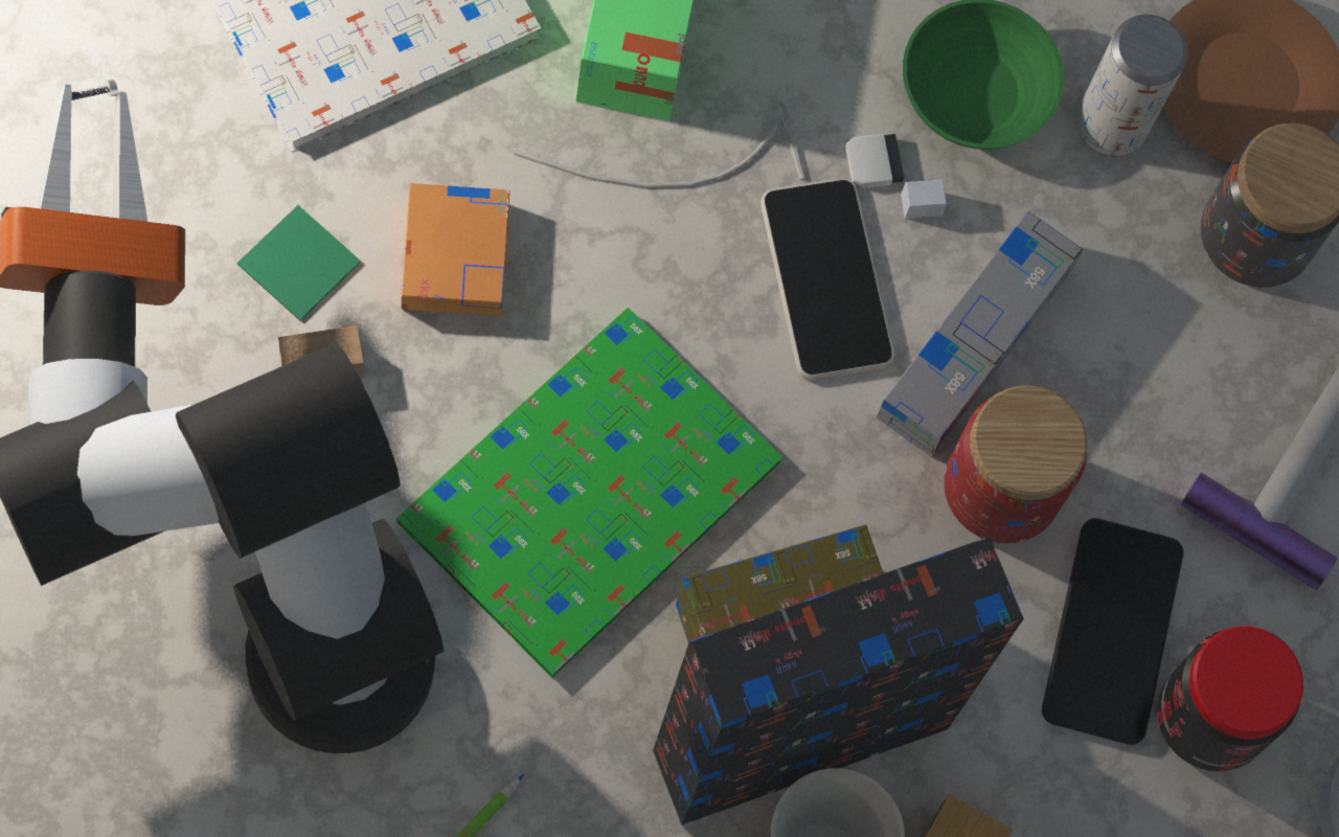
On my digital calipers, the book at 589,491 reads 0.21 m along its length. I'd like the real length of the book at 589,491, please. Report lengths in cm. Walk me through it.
Physical size ≈ 21.0 cm, as given
No estimate is needed, so the answer is 21.0 cm.
